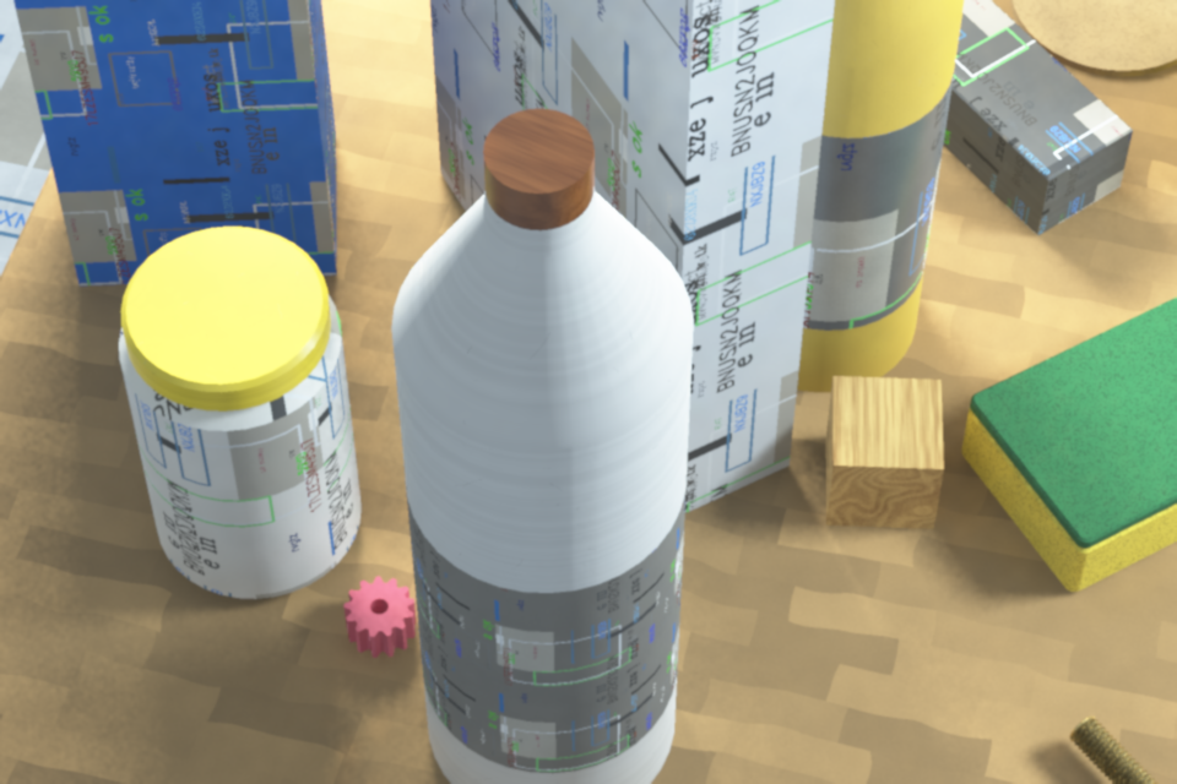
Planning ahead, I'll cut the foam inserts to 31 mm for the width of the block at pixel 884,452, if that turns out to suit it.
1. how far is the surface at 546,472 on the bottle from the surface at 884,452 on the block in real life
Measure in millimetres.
about 253 mm
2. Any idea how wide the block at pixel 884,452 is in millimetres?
about 42 mm
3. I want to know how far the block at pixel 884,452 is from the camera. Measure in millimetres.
about 1072 mm
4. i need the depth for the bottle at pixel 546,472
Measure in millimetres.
about 848 mm
